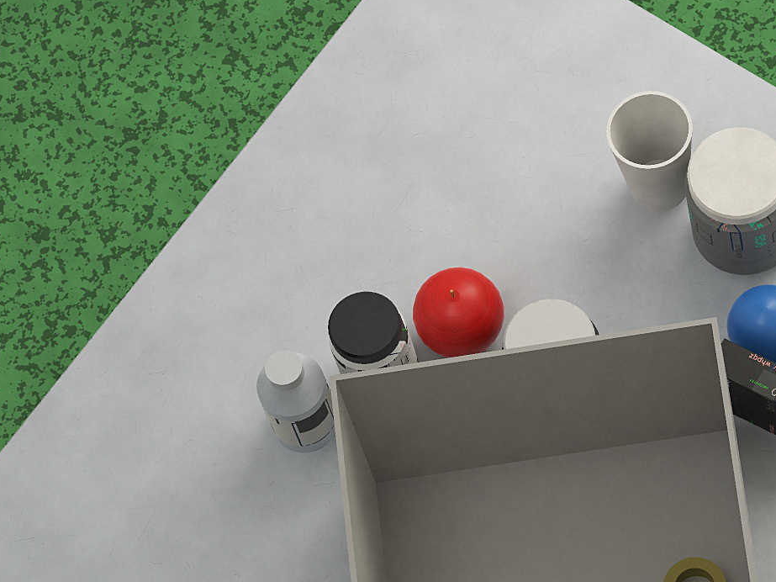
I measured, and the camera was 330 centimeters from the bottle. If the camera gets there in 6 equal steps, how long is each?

55 centimeters

